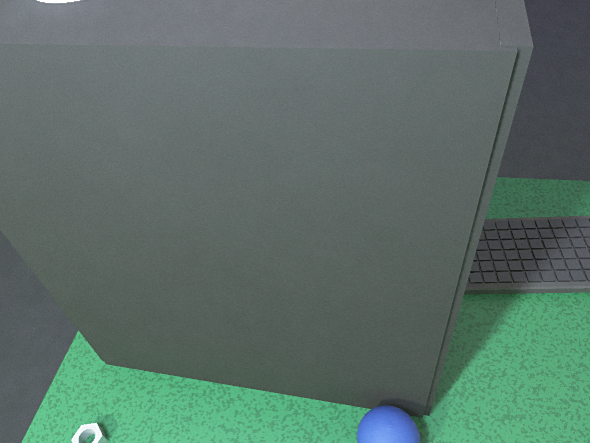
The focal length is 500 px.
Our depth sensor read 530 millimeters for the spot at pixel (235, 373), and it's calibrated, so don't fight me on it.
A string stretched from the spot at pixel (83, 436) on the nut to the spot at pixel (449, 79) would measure 507 millimeters.
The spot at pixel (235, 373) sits 530 millimeters from the camera.
